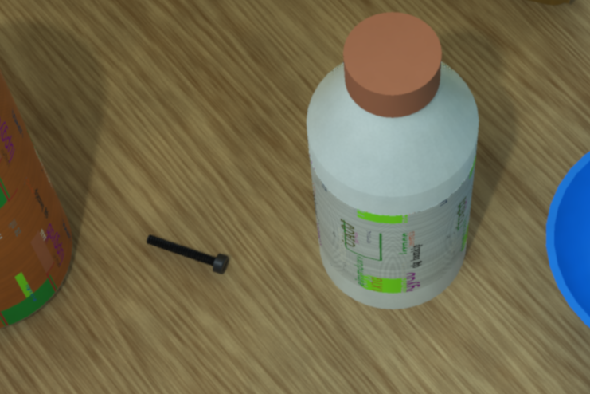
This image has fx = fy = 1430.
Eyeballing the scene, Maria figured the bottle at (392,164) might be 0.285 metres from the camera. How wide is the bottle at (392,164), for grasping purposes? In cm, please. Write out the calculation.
Distance ~ 46.9 cm
Edge pixels: (310, 160), (474, 160)
Span in the image = 474 - 310 = 164 px
True span = distance * span in the image / focal length = 46.9 * 164 / 1430 = 5.4 cm
